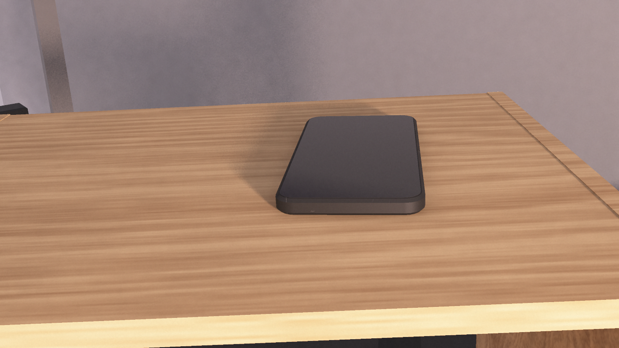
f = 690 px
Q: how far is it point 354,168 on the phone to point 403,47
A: 2733 millimetres.
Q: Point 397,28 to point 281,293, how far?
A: 2842 millimetres.
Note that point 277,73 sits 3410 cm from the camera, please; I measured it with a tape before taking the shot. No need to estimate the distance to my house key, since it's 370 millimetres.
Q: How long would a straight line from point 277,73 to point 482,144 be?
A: 3065 millimetres.
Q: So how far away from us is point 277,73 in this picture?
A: Roughly 3410 millimetres. The 3410 cm figure must have the wrong number or unit.
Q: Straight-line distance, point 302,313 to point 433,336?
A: 2406 millimetres.
